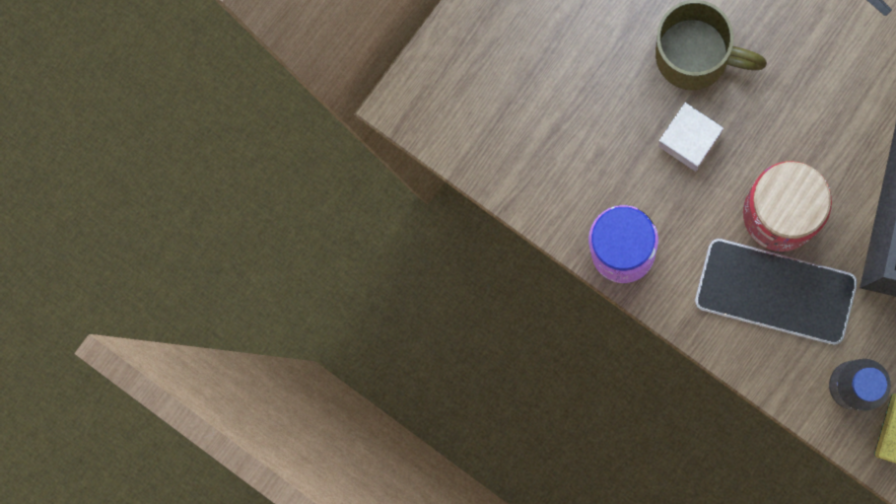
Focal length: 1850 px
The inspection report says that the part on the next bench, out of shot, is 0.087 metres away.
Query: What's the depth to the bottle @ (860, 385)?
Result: Roughly 1.68 metres.
